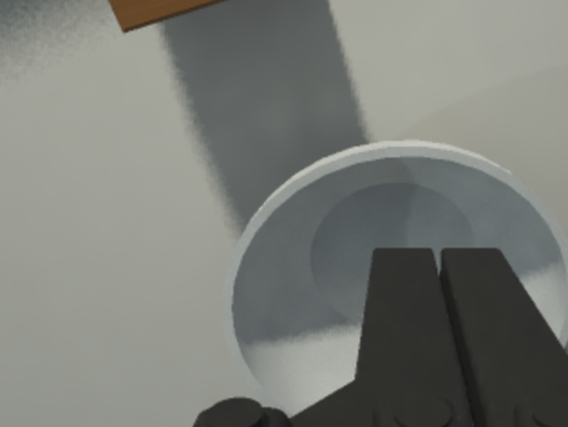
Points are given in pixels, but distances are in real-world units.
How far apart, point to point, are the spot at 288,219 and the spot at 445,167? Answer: Approximately 5.3 cm
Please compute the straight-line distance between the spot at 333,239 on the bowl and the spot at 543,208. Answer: Approximately 7.4 cm
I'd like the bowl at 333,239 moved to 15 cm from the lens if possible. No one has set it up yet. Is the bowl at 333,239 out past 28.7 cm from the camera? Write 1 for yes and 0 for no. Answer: 0
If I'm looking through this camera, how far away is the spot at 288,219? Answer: Approximately 22.1 cm
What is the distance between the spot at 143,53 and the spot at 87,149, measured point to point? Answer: Approximately 3.7 cm
